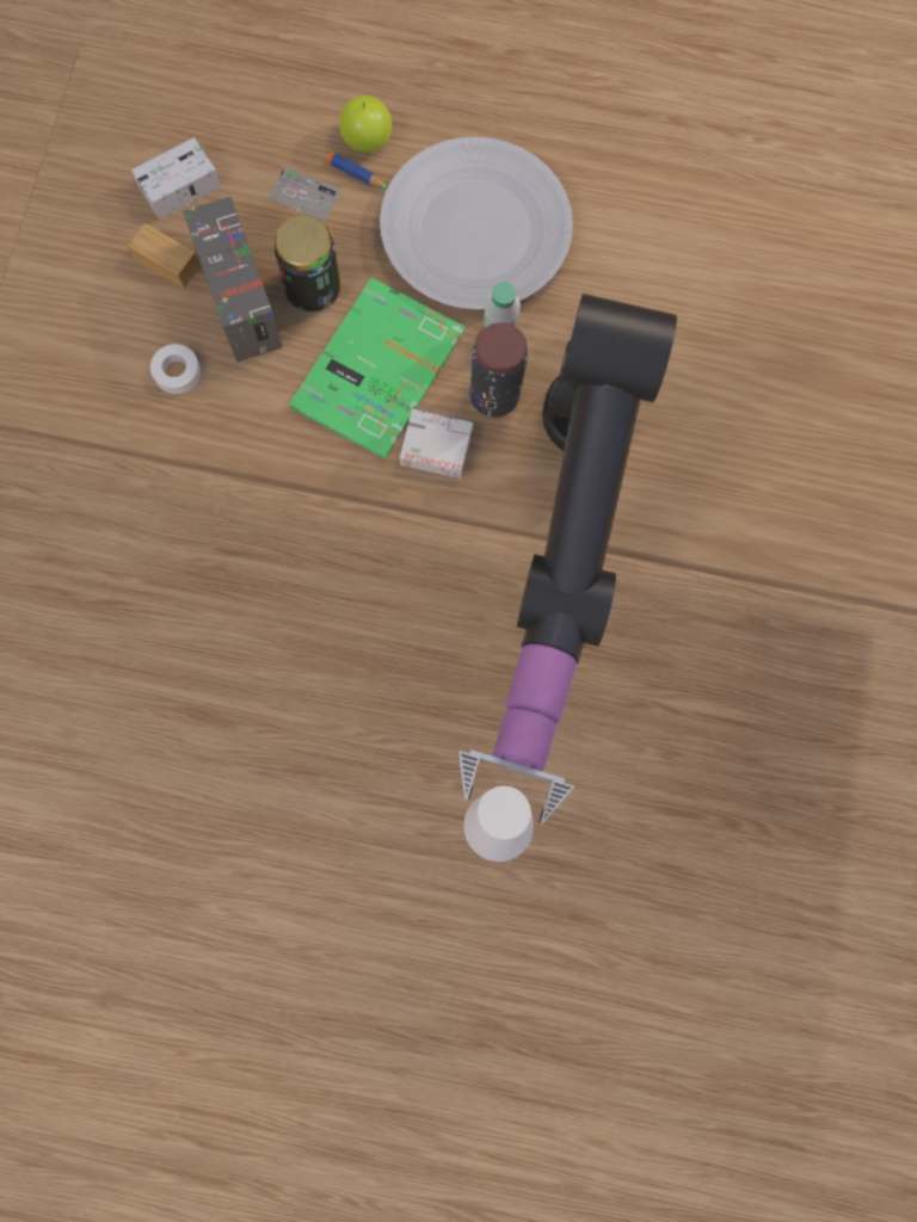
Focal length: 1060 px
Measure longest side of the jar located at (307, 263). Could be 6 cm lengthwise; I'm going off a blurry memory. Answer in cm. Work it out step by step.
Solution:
Depth ≈ 135.3 cm
Edge pixels: (297, 216), (316, 310)
Size in pixels = sqrt((316 - 297)^2 + (310 - 216)^2) = 96 px
Actual size = depth * size in pixels / focal length = 135.3 * 96 / 1060 = 12.3 cm
